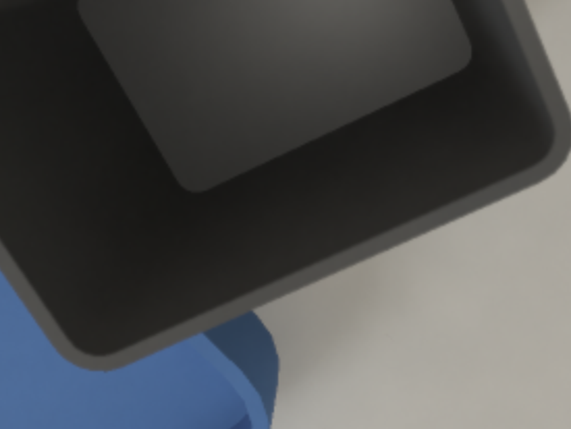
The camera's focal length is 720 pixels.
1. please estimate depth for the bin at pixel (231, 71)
0.195 m
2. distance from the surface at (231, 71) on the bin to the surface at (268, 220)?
0.057 m
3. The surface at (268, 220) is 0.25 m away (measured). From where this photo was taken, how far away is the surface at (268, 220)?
0.25 m
